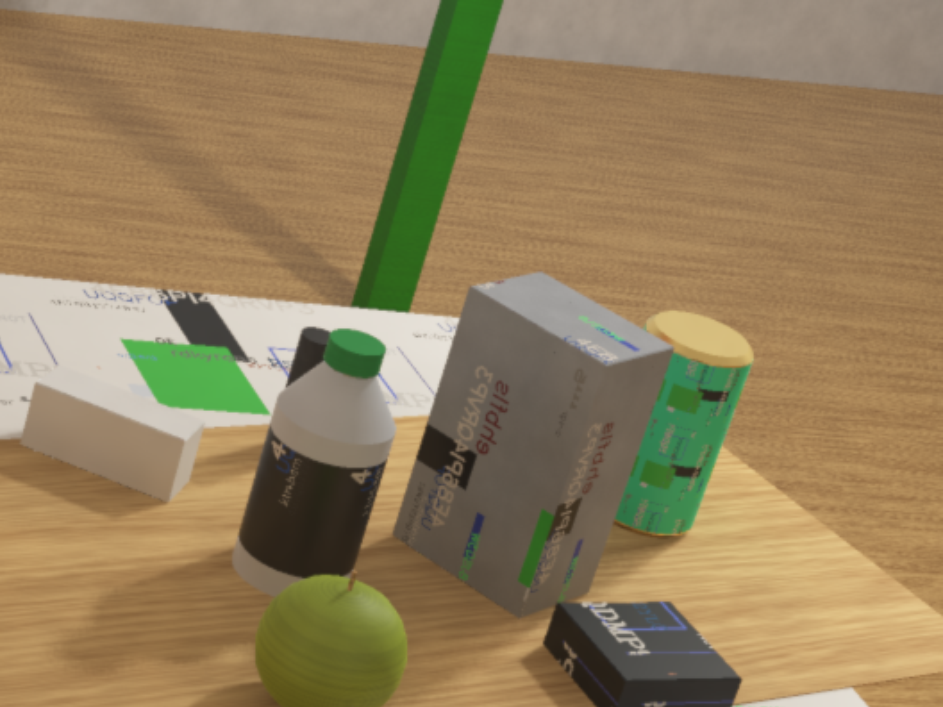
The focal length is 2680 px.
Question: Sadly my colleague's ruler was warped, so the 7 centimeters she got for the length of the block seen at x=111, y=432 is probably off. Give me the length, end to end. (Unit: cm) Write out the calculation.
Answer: Distance ≈ 146.5 cm
Edge pixels: (31, 402), (191, 464)
Size in the image = √((191 − 31)² + (464 − 402)²) = 172 px
Physical size = distance × size in the image / focal length = 146.5 × 172 / 2680 = 9.4 cm
